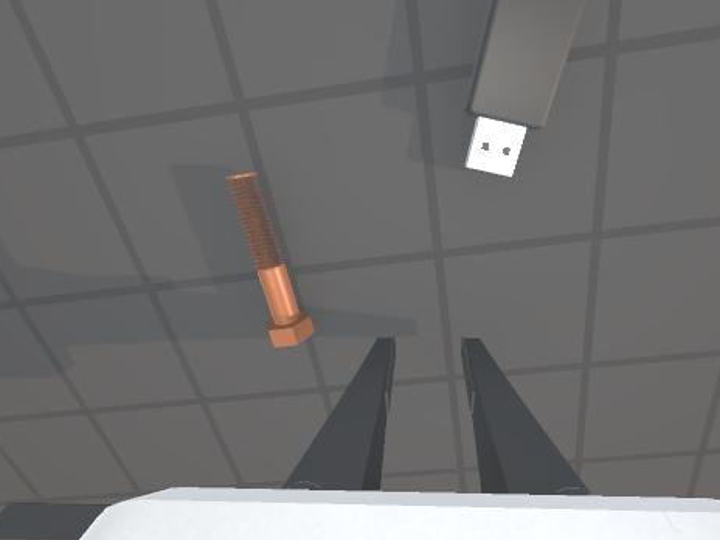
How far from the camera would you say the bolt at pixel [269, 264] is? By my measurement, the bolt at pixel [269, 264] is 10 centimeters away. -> 10 centimeters
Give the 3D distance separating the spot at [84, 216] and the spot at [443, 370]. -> ~11.8 centimeters
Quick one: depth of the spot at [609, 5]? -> ~7.2 centimeters
